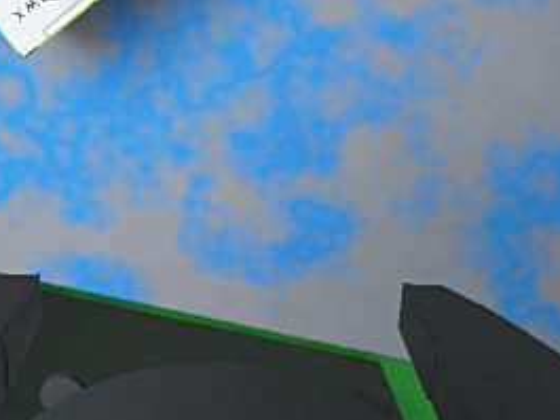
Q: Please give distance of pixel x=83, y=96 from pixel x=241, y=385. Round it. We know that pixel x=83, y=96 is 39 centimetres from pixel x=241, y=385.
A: 39 centimetres
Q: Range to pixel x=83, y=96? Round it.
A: 47 centimetres
